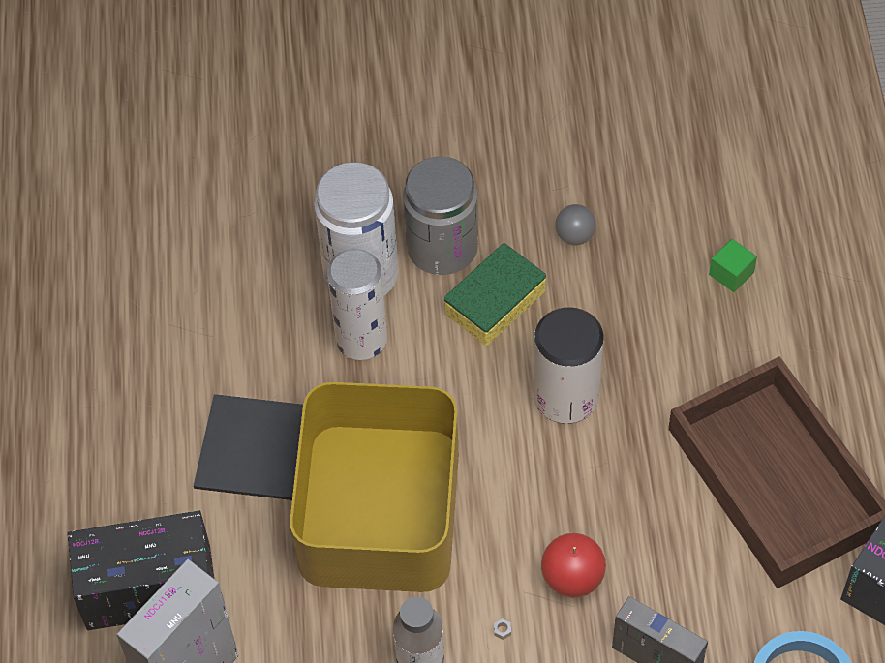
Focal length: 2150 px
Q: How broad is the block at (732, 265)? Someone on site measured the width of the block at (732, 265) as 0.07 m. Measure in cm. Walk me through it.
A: True span = 7.0 cm, as given
Answer: 7.0 cm
